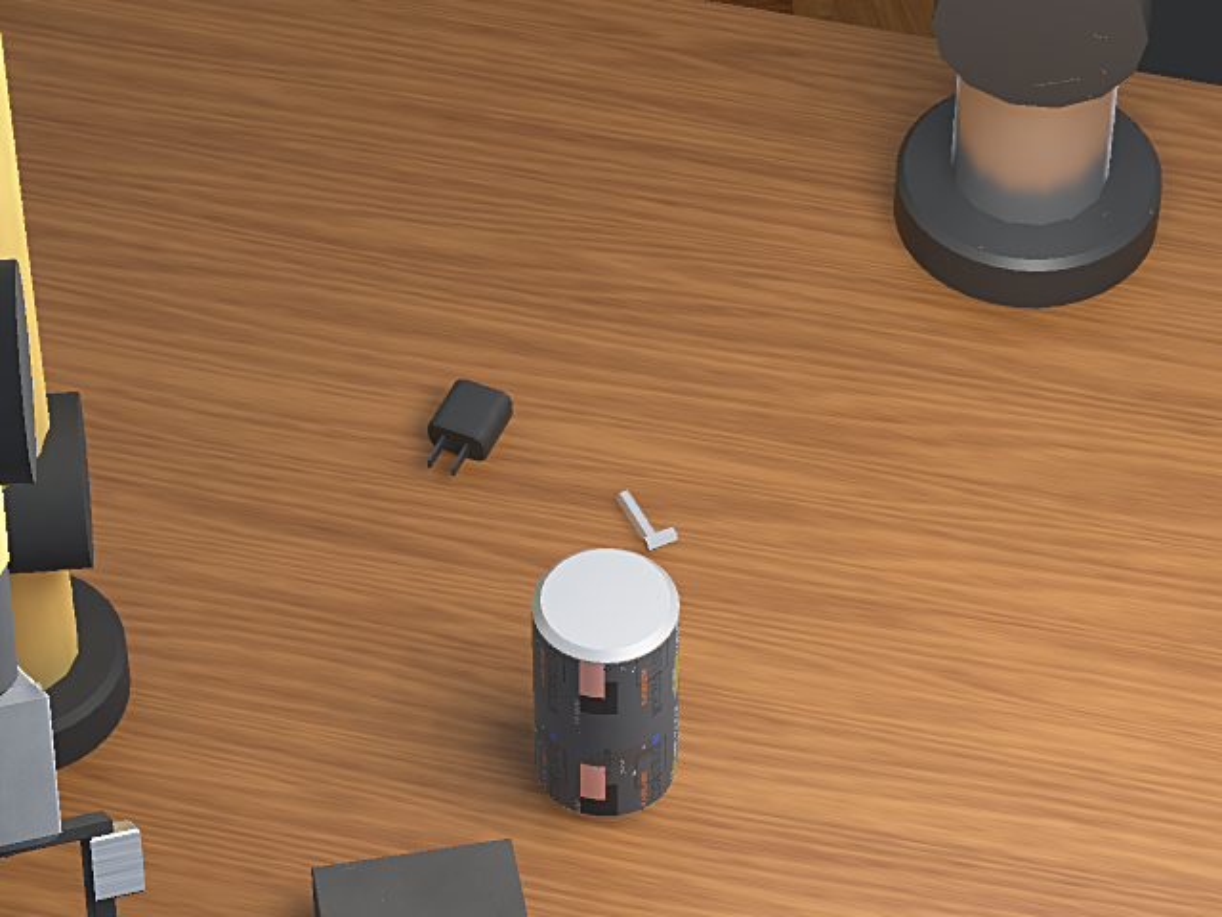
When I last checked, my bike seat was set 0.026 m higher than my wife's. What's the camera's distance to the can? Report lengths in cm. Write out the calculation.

Actual span ≈ 6.4 cm
Edges: (533, 682), (676, 682)
Apparent span = 676 − 533 = 143 px
Focal length ≈ 4910 px
Depth = focal length × actual span / apparent span = 4910 × 6.4 / 143 = 219.7 cm
